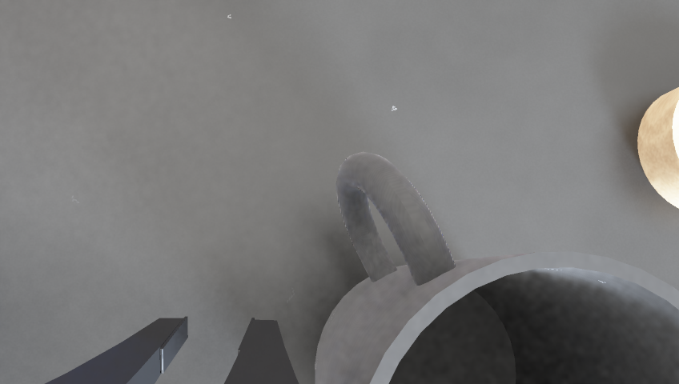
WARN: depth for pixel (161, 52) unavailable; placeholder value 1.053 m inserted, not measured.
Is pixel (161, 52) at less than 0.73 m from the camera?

Yes

